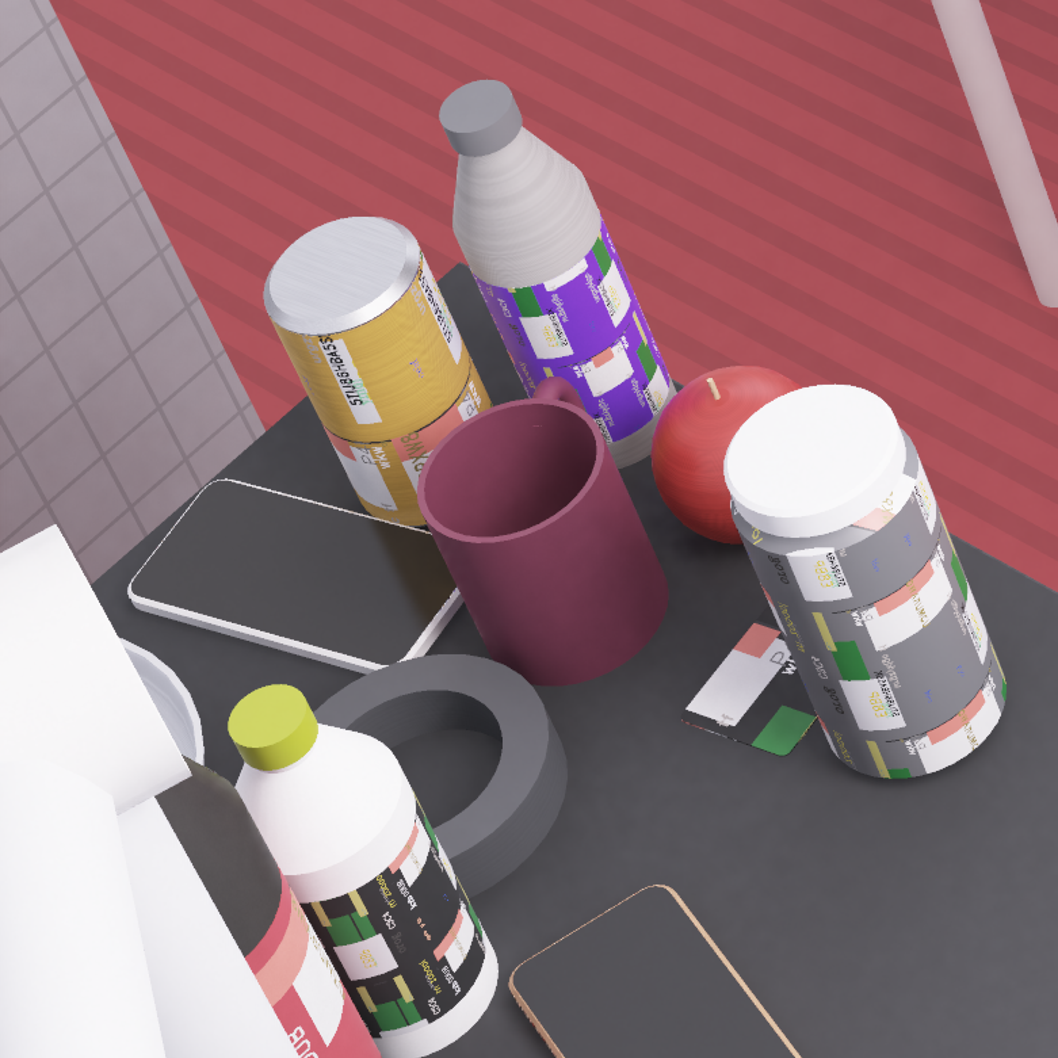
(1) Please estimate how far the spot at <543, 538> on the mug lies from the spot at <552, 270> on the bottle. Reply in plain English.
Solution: The distance is about 0.12 metres.
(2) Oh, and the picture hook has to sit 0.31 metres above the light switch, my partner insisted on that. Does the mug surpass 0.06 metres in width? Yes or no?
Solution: yes
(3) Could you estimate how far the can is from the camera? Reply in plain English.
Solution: 2.31 metres or so.
